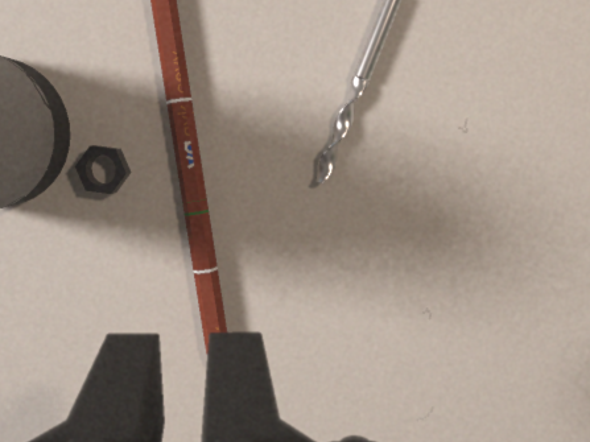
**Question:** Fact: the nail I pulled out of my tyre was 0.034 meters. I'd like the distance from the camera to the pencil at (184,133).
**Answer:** 0.208 meters

